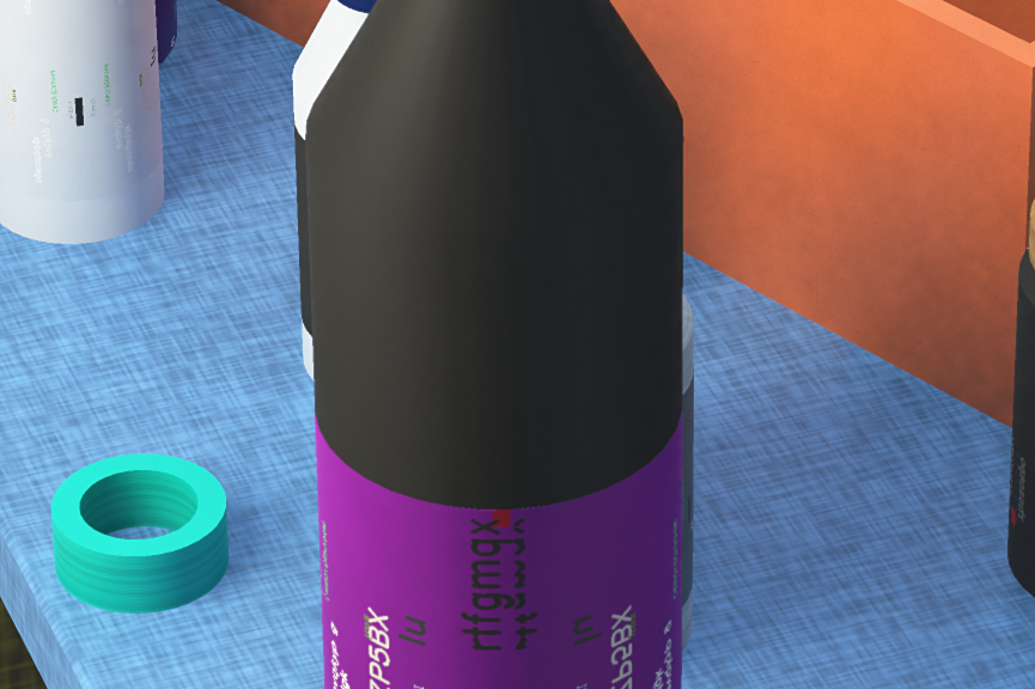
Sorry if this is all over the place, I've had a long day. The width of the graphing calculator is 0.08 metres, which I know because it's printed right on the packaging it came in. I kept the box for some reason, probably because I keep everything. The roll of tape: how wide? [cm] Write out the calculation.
Distance ≈ 174.1 cm
Endpoints: (52, 537), (227, 529)
Size in the image = √((227 − 52)² + (537 − 529)²) = 175 px
Focal length ≈ 6500 px
Actual size = distance × size in the image / focal length = 174.1 × 175 / 6500 = 4.7 cm
